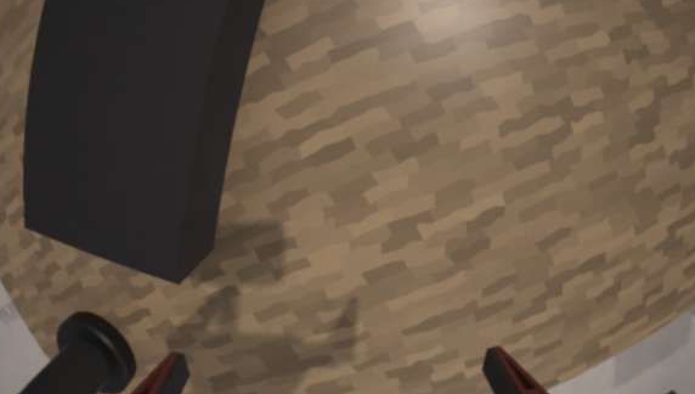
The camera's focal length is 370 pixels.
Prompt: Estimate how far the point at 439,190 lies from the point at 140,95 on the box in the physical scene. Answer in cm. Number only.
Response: 19.2

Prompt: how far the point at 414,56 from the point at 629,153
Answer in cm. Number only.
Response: 18.6

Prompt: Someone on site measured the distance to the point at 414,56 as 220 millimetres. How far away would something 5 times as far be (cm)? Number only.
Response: 110

